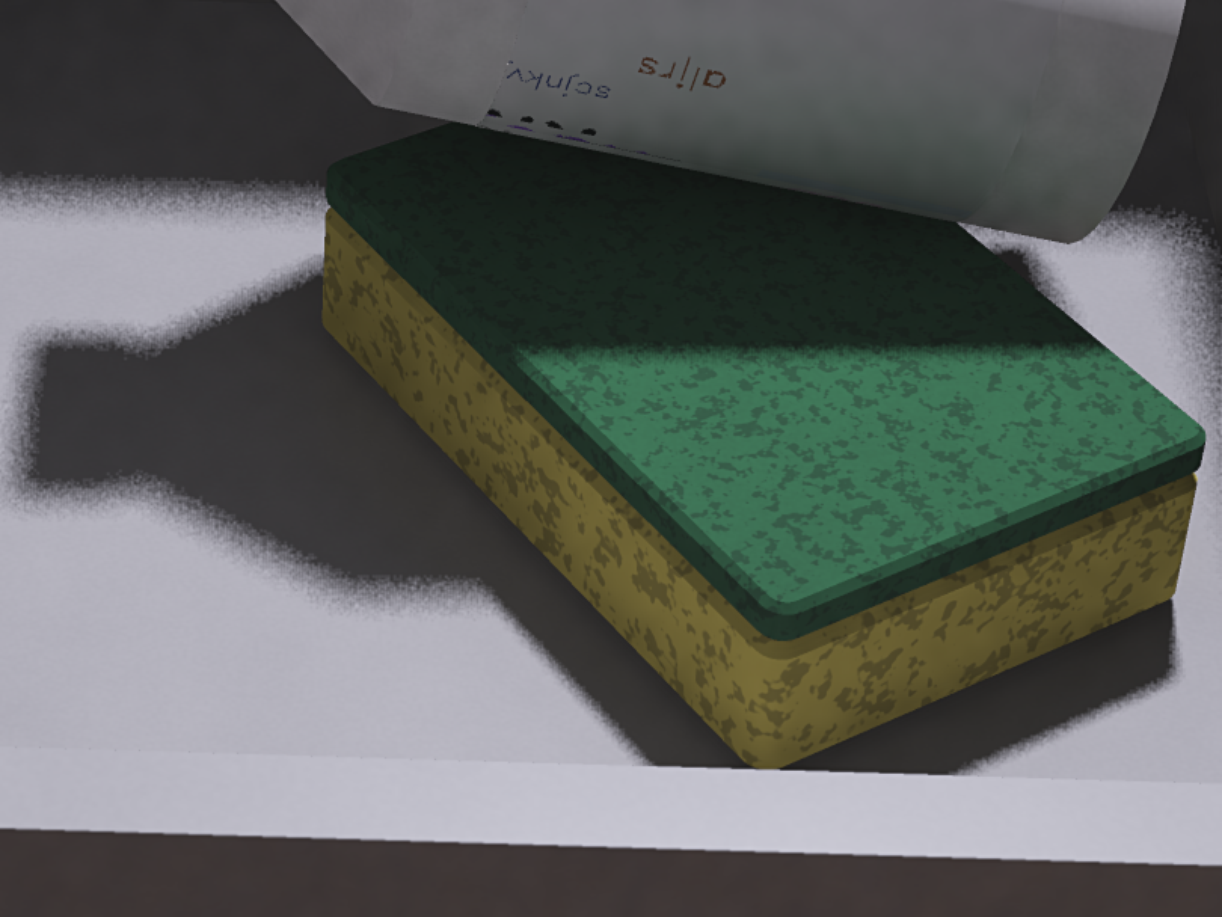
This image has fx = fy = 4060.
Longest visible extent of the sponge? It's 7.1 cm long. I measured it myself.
7.1 cm

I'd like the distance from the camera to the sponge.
about 36 cm

